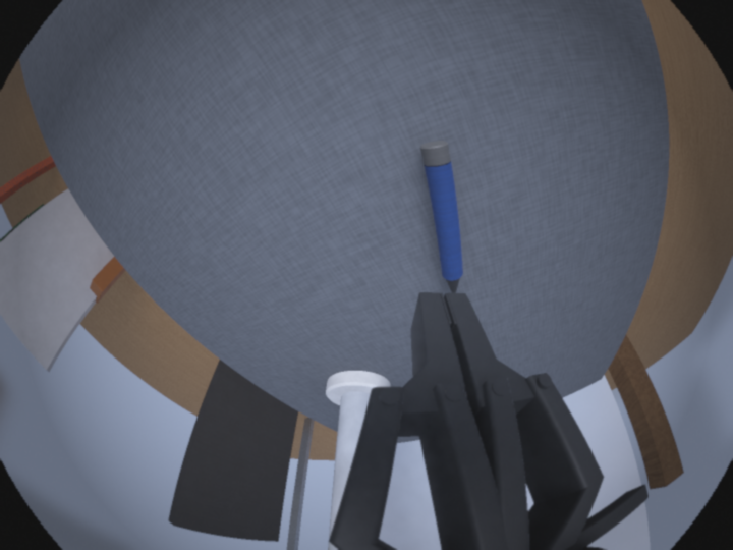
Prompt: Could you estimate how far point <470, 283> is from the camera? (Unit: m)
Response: 0.214 m

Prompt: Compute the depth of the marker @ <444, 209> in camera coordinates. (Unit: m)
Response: 0.154 m

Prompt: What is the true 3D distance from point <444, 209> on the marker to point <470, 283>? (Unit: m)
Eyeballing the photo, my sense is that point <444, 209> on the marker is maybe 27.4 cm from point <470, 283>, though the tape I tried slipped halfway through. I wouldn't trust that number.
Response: 0.089 m

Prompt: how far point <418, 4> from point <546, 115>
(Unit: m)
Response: 0.11 m

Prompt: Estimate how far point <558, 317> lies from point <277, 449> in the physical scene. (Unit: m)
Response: 1.473 m

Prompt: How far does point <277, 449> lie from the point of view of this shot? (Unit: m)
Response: 1.13 m

